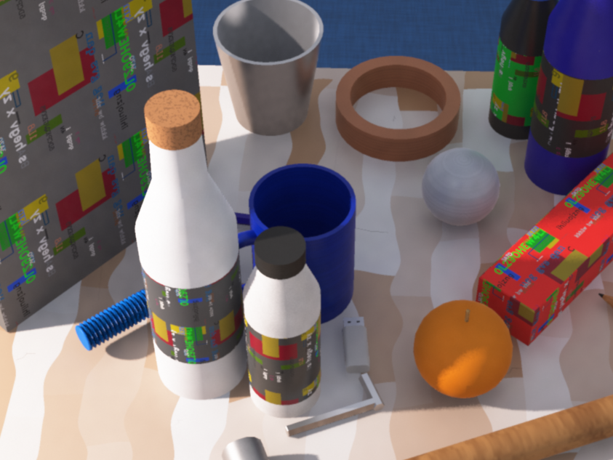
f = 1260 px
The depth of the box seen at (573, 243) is 86.7 centimetres.
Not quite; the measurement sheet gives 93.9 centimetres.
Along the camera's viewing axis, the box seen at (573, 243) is 93.9 centimetres out.
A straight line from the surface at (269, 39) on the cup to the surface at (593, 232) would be 33.1 centimetres long.
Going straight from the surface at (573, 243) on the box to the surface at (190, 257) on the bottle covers 31.3 centimetres.
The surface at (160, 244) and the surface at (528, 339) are 29.6 centimetres apart.
